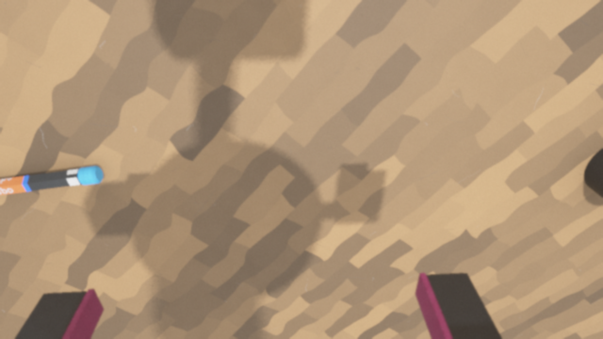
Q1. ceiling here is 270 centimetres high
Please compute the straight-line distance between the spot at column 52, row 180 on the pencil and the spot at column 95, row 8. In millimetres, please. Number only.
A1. 91

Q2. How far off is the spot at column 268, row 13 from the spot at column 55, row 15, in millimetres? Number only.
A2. 90

